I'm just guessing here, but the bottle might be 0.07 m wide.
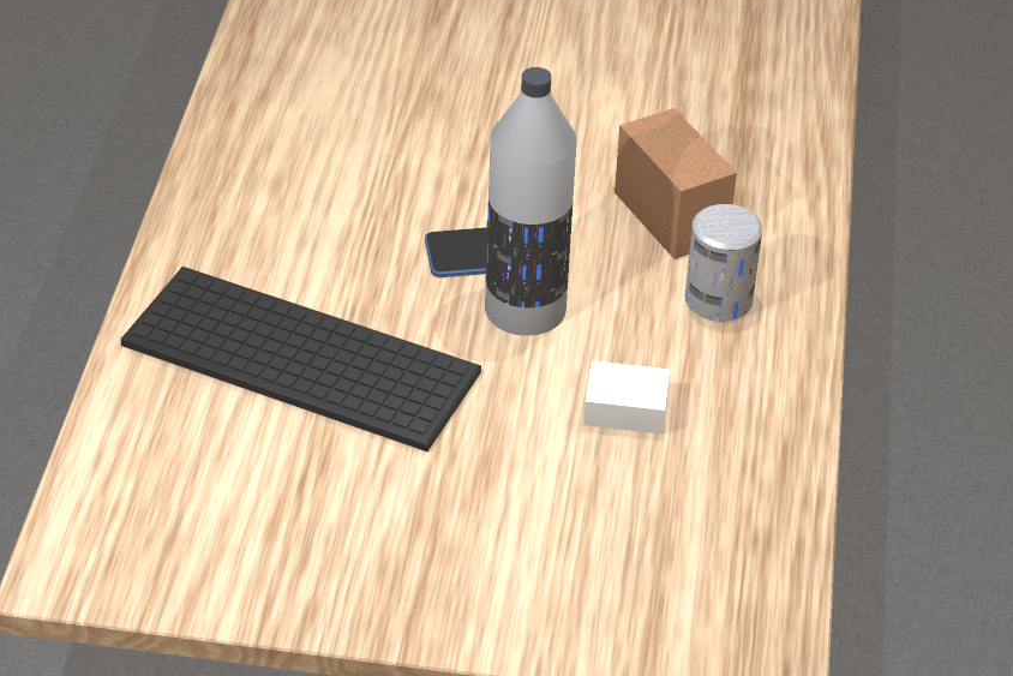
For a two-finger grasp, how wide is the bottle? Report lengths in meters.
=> 0.09 m
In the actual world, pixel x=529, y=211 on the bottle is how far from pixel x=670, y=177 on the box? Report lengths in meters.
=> 0.23 m
